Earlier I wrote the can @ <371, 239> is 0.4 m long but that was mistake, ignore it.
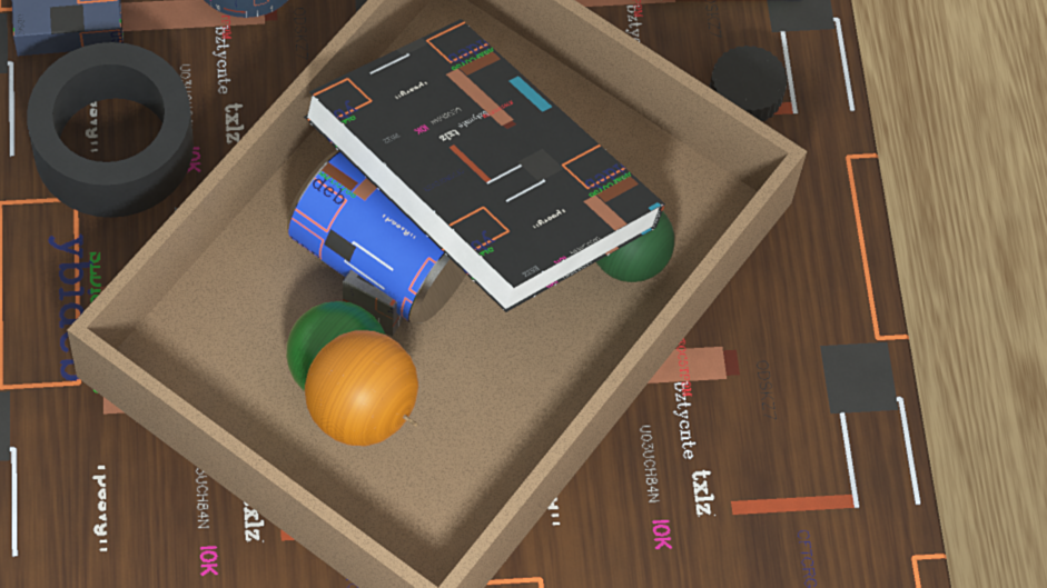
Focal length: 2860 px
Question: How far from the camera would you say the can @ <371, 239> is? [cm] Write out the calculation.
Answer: True size ~ 12.1 cm
Edge pixels: (304, 185), (438, 310)
Size in pixels = sqrt((438 - 304)**2 + (310 - 185)**2) = 183 px
Distance from the camera = focal length * true size / size in pixels = 2860 * 12.1 / 183 = 189.1 cm
